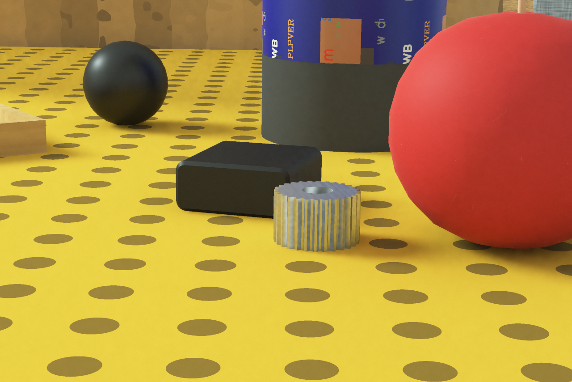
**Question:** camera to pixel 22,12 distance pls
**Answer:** 94.7 cm from the camera.

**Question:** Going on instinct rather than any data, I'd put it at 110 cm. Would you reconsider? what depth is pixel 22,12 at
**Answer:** The depth is 94.7 cm.

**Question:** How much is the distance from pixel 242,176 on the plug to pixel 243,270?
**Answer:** 6.5 cm

